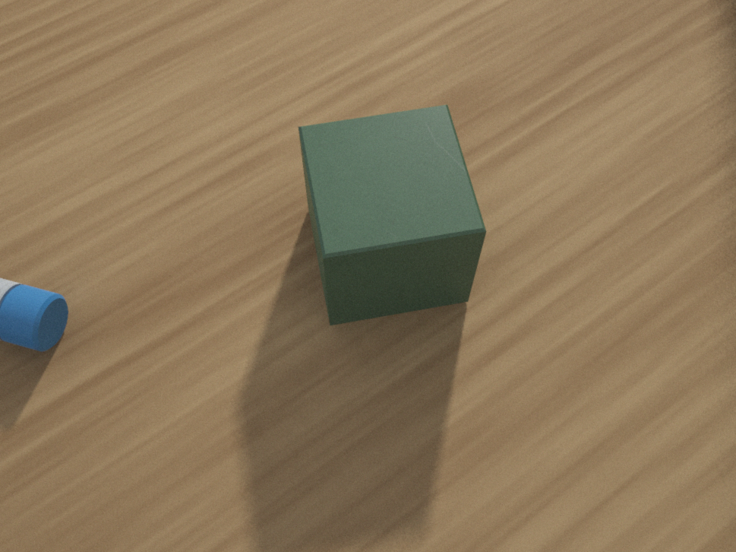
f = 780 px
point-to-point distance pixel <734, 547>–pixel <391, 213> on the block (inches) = 4.7
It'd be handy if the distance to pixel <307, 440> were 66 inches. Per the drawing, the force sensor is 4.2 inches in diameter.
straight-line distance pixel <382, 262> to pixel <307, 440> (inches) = 2.1
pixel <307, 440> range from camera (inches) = 8.1
